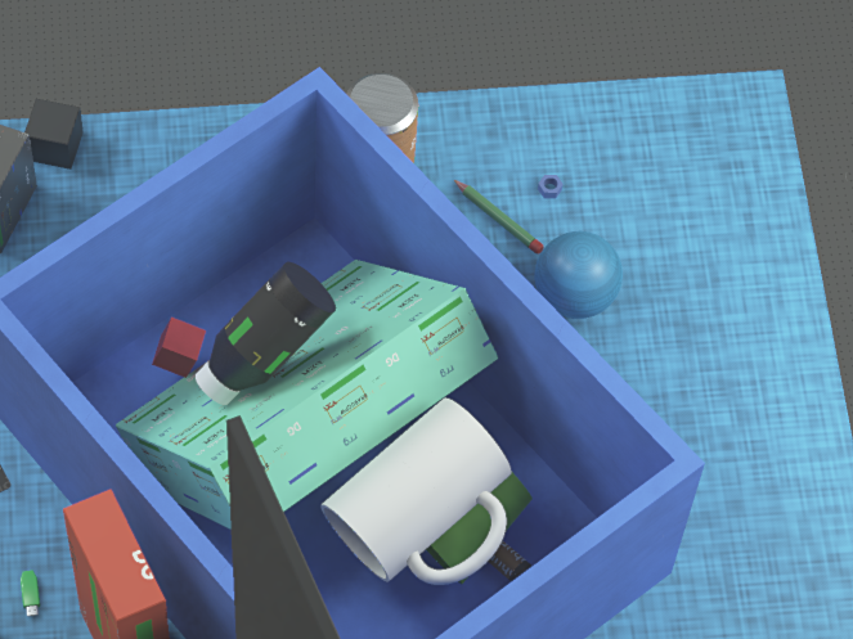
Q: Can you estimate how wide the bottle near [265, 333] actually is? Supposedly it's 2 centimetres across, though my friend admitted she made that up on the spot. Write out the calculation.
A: Distance ≈ 180.1 cm
Edge pixels: (236, 312), (286, 361)
Span in the image = √((286 − 236)² + (361 − 312)²) = 70 px
Focal length ≈ 2680 px
True span = distance × span in the image / focal length = 180.1 × 70 / 2680 = 4.7 cm
